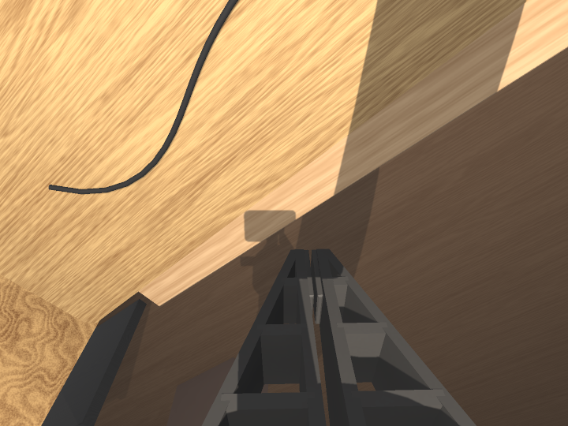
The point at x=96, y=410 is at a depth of 135 cm.
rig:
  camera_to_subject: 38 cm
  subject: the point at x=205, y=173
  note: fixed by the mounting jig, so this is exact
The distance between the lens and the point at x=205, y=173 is 38 cm.
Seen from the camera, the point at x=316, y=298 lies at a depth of 10 cm.
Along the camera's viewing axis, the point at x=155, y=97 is 33 cm out.
